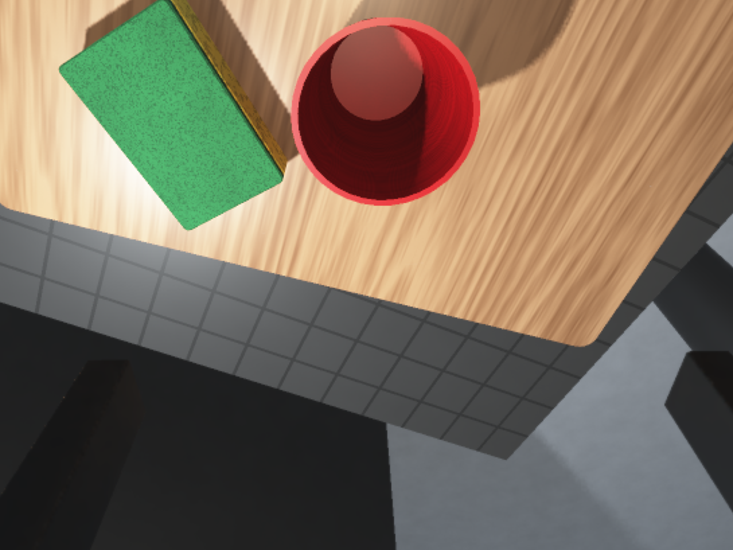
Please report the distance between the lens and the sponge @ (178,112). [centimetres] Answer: 30.1
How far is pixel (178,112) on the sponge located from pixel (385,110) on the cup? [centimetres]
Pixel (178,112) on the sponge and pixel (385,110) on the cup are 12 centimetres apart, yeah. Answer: 12
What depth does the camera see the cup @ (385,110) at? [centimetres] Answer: 33.3
